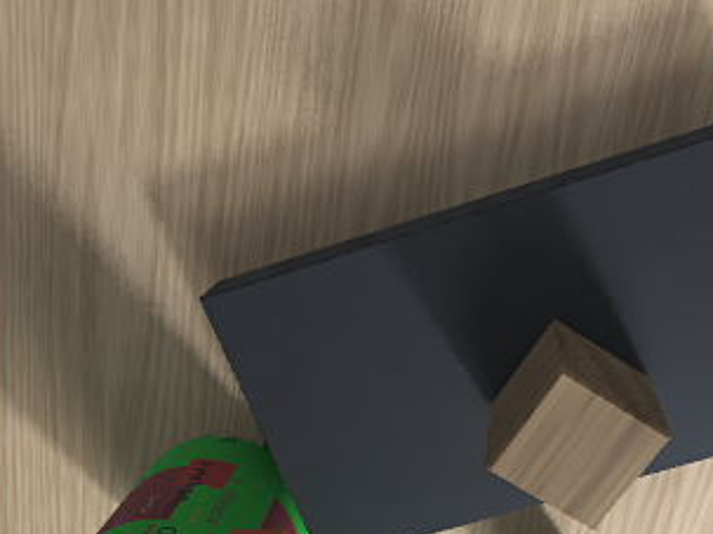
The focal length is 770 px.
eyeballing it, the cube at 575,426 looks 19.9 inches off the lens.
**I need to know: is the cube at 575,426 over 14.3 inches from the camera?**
no

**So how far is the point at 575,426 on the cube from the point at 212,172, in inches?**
6.5

